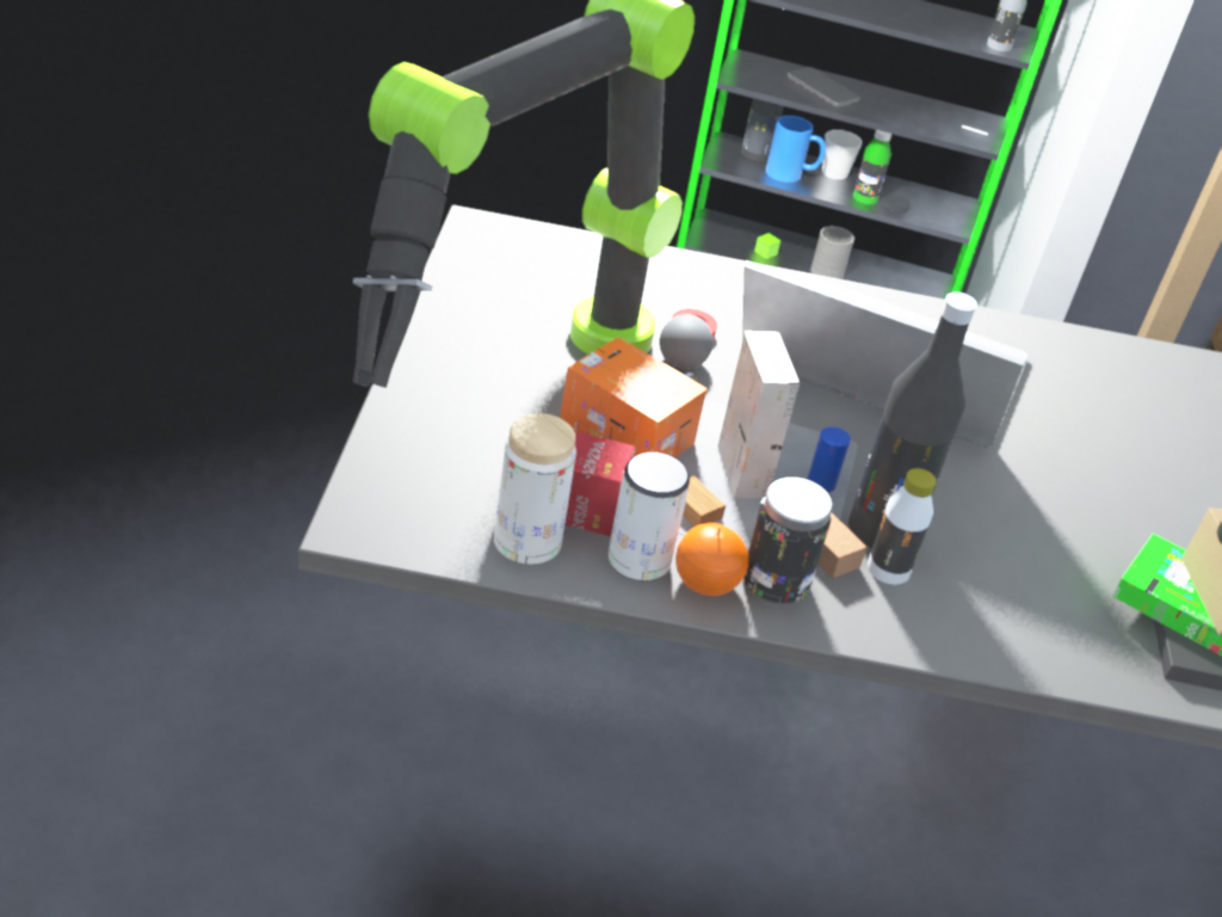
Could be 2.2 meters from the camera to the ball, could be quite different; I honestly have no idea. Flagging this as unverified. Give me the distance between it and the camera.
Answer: approx. 1.74 meters
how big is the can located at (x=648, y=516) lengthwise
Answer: approx. 0.13 meters
